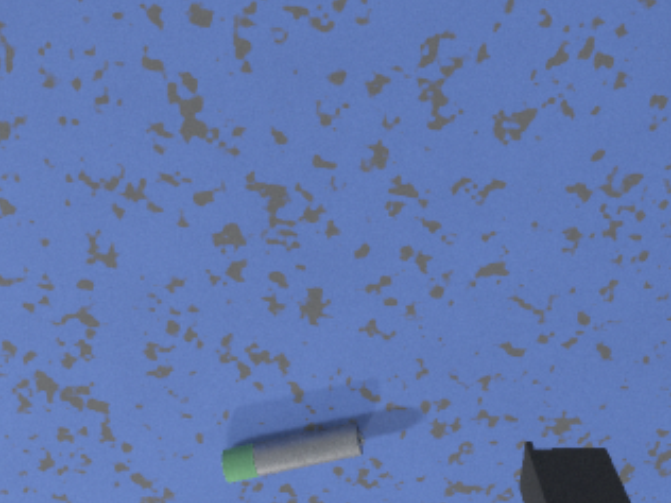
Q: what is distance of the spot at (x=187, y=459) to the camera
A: 27.9 centimeters.
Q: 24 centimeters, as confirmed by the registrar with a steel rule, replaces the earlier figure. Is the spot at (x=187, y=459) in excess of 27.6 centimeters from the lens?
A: No.
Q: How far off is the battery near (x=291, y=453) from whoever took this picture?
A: 23 centimeters.
